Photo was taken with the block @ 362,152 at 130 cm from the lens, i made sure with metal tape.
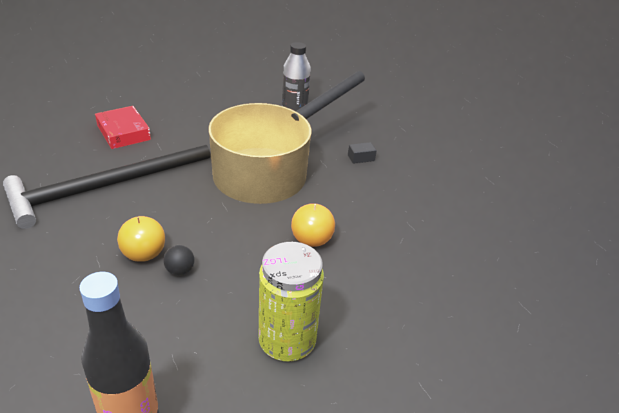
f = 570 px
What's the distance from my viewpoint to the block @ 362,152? 130 cm
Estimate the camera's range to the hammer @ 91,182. 115.6 cm
